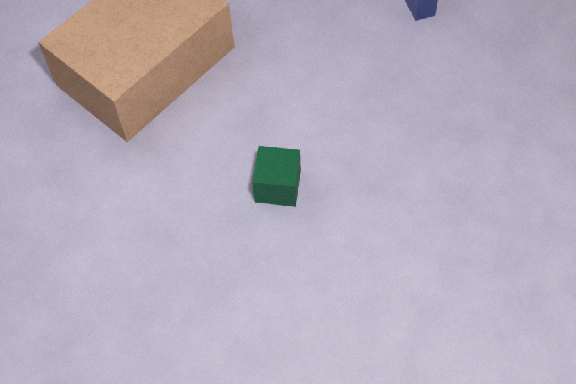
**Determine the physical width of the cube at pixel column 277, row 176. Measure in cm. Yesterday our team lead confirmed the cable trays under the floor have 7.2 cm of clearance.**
around 5.4 cm

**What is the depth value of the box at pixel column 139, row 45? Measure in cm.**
around 113 cm

